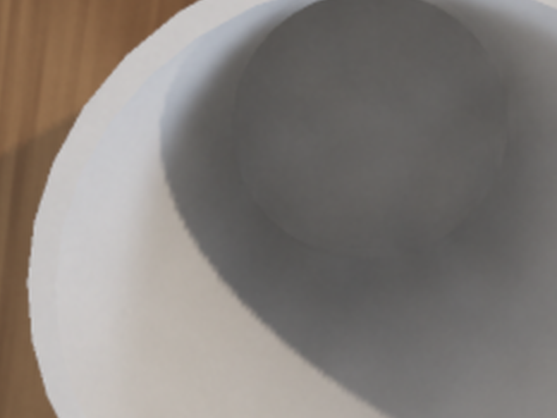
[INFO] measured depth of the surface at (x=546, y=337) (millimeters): 153
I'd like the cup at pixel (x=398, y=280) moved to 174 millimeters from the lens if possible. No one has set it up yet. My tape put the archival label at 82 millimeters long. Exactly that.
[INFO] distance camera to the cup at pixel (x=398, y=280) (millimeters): 189
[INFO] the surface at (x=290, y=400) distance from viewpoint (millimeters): 156
